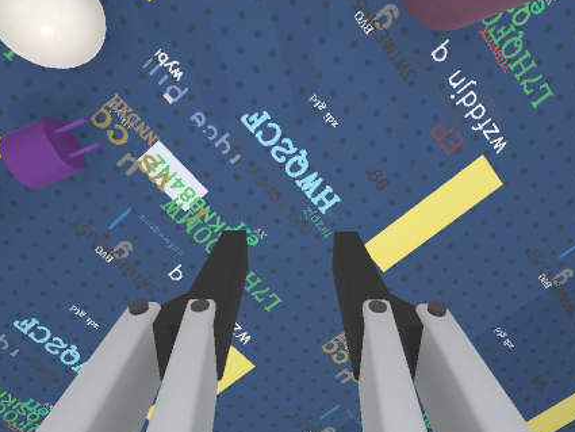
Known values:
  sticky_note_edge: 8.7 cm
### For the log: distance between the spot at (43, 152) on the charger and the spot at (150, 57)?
about 6.8 cm

